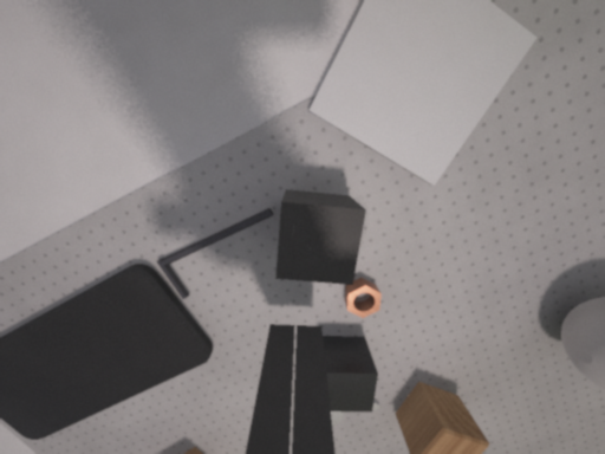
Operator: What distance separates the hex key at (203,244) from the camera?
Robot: The depth is 5.5 inches.
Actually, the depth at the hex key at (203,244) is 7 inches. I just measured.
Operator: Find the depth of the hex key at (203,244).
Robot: According to the information above, 7 inches.
